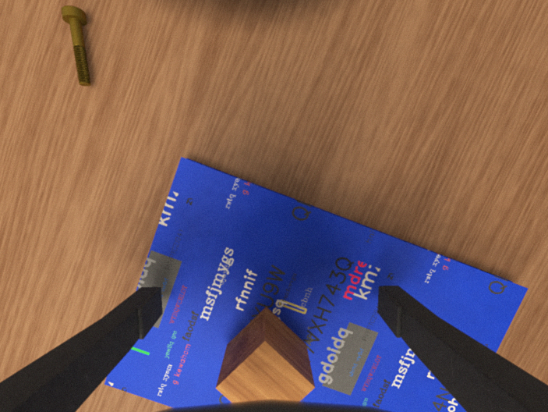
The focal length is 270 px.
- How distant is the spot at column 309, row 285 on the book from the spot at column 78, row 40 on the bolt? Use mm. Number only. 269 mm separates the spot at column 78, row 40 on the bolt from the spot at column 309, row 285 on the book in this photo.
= 269
